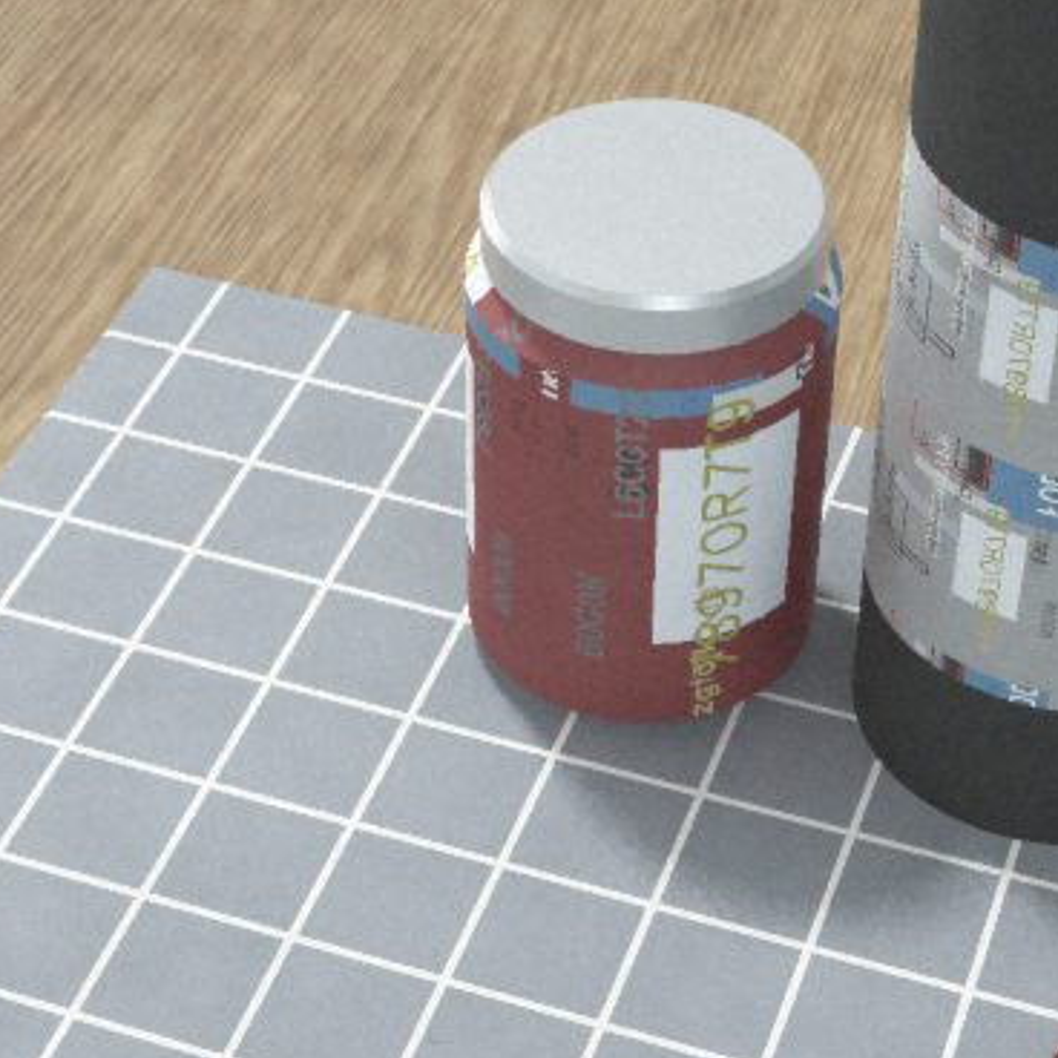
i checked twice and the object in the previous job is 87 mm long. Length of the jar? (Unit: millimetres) It's 135 mm long.
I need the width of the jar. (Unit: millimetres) Just about 76 mm.
